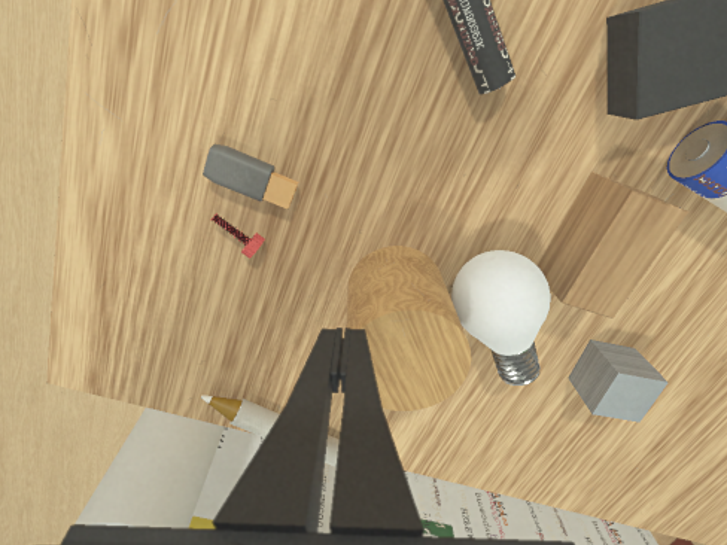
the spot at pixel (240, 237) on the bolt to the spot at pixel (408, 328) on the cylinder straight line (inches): 4.4
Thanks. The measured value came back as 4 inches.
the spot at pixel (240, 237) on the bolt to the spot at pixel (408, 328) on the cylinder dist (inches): 4
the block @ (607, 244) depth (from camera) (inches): 7.4
